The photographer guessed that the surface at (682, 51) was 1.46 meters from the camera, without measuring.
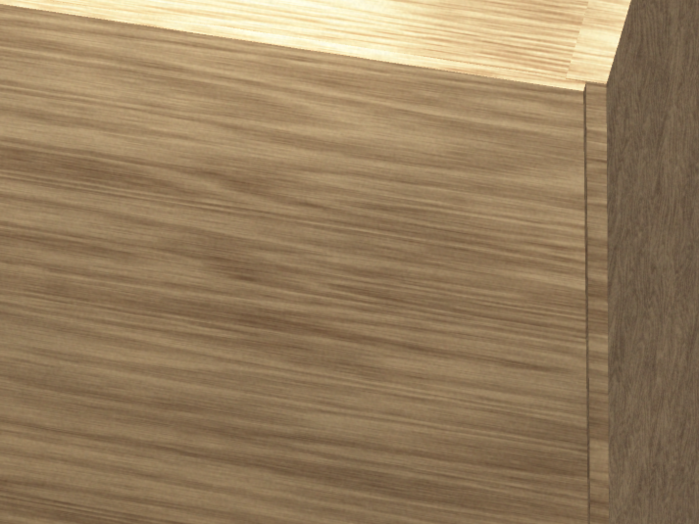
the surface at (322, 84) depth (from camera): 1.42 meters
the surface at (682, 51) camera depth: 1.54 meters
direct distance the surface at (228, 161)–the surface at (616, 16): 0.12 meters
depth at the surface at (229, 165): 1.45 meters
